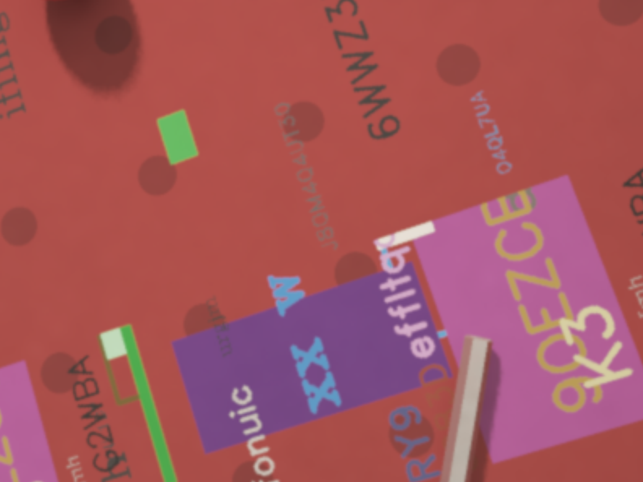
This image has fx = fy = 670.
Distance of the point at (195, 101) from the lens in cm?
20 centimeters
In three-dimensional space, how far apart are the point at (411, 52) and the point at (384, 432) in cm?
10.9 centimeters
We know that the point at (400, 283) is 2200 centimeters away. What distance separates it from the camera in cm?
Roughly 19.1 centimeters. The 2200 centimeters figure must have the wrong number or unit.
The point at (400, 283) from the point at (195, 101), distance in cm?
8.2 centimeters
